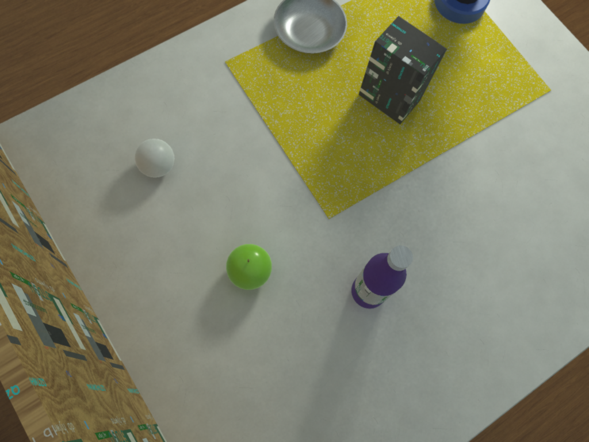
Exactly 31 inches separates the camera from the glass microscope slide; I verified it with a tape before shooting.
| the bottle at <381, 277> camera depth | 30 inches. |
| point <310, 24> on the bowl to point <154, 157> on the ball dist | 17 inches. |
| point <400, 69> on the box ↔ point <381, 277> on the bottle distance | 14 inches. |
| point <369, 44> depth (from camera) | 43 inches. |
